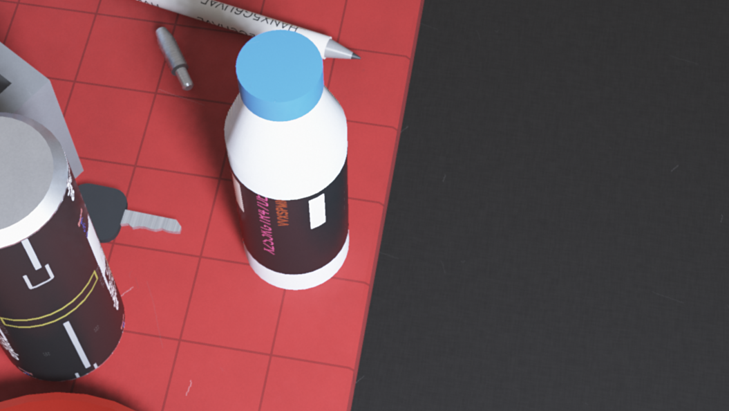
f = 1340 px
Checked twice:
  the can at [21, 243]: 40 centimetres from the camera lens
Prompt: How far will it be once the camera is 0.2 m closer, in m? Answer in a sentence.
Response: That comes to 0.2 m.

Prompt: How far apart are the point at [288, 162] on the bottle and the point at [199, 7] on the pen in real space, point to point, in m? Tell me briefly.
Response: 0.158 m

